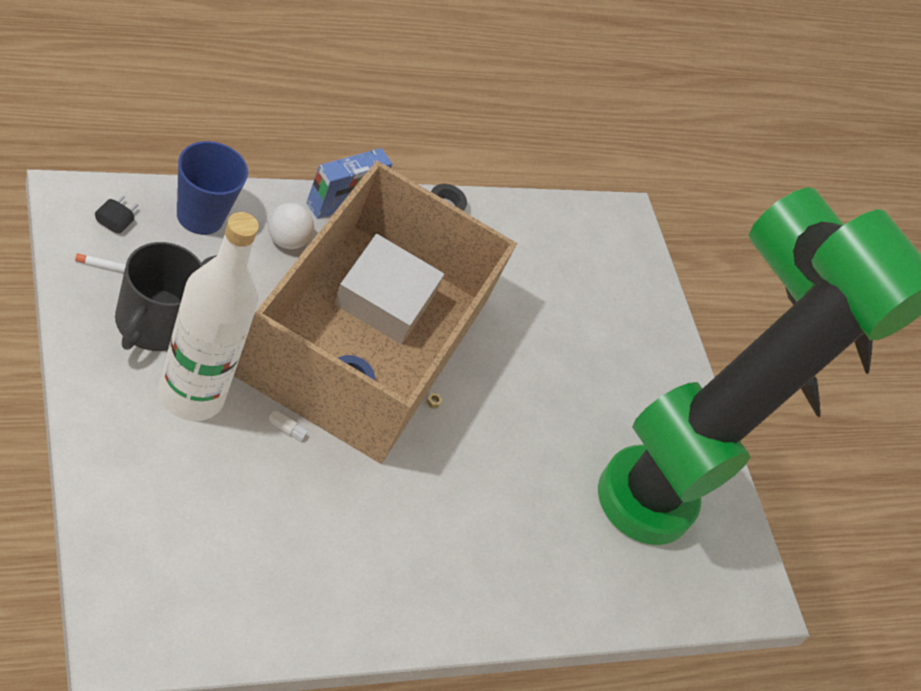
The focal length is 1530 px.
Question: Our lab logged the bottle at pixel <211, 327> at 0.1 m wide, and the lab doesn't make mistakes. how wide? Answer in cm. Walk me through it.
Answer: Physical size ≈ 10.0 cm (given)
Answer: 10.0 cm
